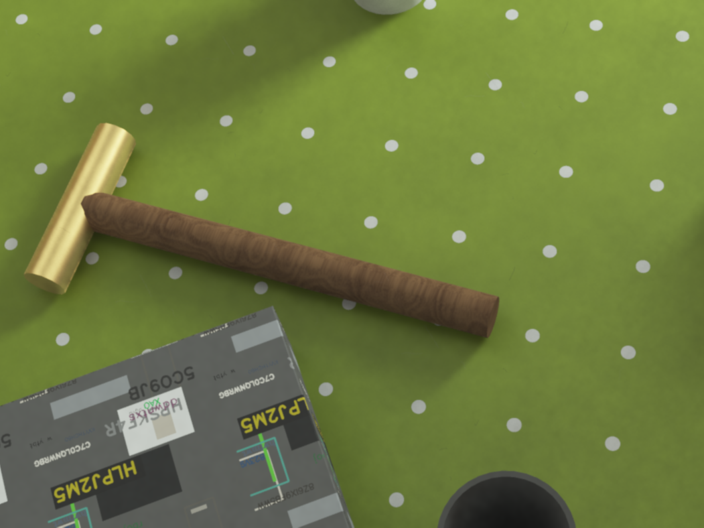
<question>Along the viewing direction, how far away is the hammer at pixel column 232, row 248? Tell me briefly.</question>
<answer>The camera is 78.5 centimeters from the hammer at pixel column 232, row 248.</answer>
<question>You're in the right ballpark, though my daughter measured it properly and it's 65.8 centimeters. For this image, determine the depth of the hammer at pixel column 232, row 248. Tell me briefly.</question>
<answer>65.8 centimeters from the camera.</answer>
